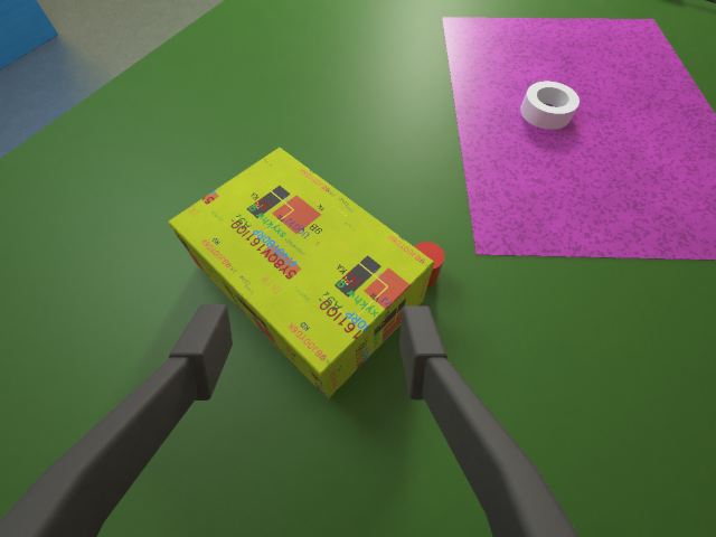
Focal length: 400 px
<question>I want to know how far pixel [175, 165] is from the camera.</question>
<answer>The z-distance from the camera to pixel [175, 165] is 15.1 inches.</answer>
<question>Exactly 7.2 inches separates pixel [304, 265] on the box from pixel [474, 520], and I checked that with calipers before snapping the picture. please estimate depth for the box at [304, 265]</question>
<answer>In camera coordinates, the box at [304, 265] has a depth of 10 inches.</answer>
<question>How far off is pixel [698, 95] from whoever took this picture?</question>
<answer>Pixel [698, 95] has a depth from the camera of 16.9 inches.</answer>
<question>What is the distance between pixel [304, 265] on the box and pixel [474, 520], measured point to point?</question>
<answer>As the crow flies, pixel [304, 265] on the box to pixel [474, 520] is 7.2 inches.</answer>
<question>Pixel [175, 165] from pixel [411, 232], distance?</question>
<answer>A straight line from pixel [175, 165] to pixel [411, 232] would be 9.3 inches long.</answer>
